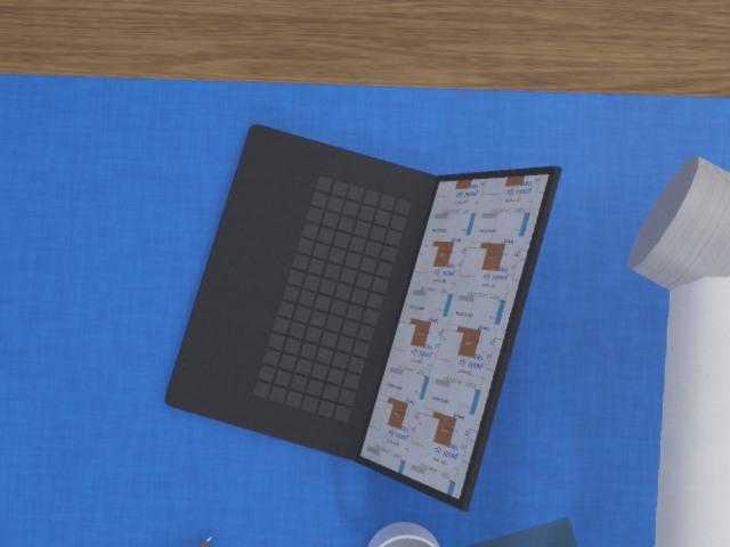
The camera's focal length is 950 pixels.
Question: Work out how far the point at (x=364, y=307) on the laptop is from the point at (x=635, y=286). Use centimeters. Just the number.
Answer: 31.7

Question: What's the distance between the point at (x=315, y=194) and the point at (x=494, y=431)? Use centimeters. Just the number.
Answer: 34.1

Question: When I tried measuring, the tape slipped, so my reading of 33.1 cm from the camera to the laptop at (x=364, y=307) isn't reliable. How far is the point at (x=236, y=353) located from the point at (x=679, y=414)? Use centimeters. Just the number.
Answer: 51.6

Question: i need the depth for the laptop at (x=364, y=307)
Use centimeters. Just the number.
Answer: 108.2

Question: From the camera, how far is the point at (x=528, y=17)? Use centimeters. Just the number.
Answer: 192.8

